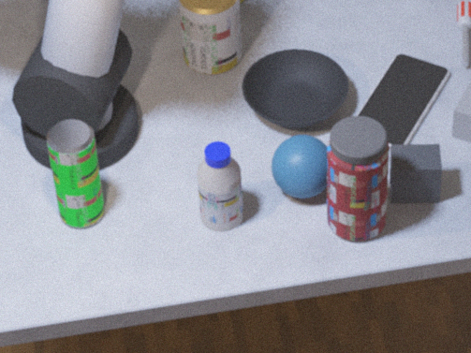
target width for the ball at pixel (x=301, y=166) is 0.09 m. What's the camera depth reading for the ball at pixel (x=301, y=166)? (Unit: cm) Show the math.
Physical span ≈ 6.3 cm
Edge pixels: (271, 165), (326, 166)
Span in pixels = √((326 - 271)² + (166 - 165)²) = 55 px
Focal length ≈ 1740 px
Depth = focal length × physical span / span in pixels = 1740 × 6.3 / 55 = 199.3 cm
